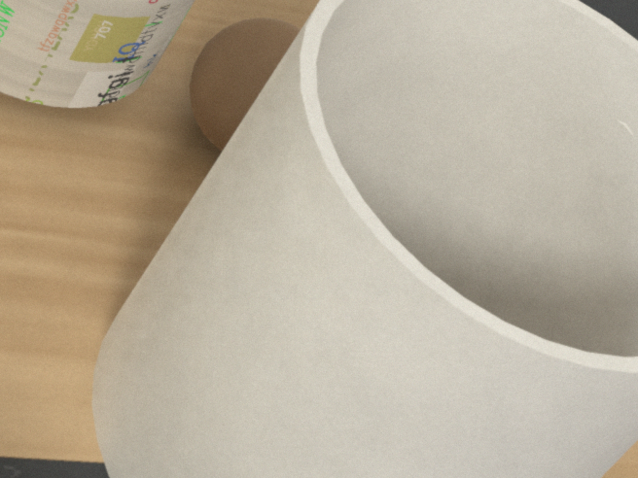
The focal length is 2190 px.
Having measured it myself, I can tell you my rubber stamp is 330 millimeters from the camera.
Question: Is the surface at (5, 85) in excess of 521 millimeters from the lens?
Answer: No

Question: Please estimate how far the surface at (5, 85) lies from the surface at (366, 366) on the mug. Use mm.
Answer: 129

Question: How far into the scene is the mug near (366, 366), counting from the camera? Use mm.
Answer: 352

